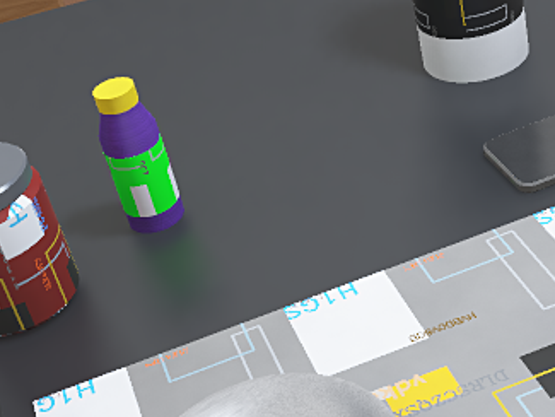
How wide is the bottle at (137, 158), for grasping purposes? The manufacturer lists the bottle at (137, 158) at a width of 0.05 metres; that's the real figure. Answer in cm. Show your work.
Actual size = 5.0 cm (from the question)
No estimate is needed, so the answer is 5.0 cm.
